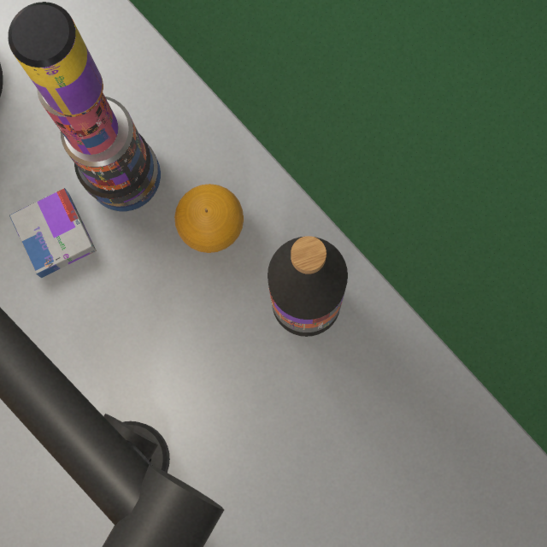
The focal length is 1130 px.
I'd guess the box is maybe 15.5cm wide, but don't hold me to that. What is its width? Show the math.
Depth ~ 127.3 cm
Edges: (24, 246), (80, 219)
Apparent span = sqrt((80 - 24)**2 + (246 - 219)**2) = 62 px
Real span = depth * apparent span / focal length = 127.3 * 62 / 1130 = 7.0 cm
